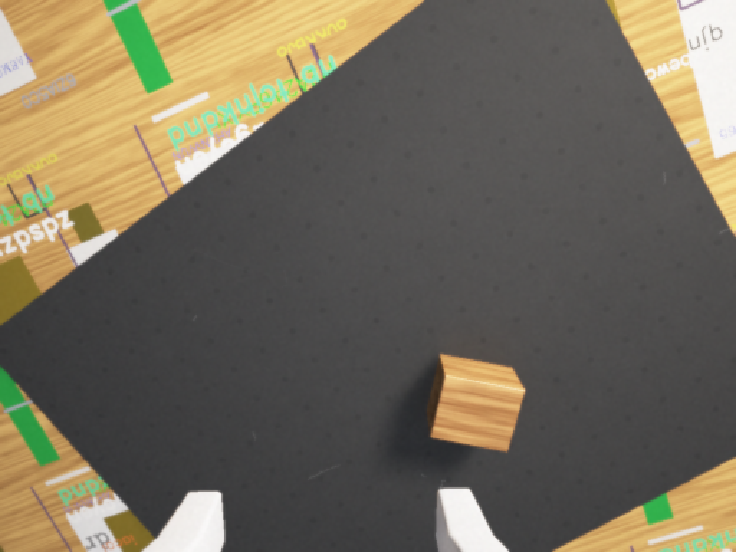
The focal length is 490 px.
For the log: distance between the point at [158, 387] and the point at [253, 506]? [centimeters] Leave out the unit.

10

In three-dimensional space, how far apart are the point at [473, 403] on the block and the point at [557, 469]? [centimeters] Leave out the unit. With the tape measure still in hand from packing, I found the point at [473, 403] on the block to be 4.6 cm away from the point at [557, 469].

4.6

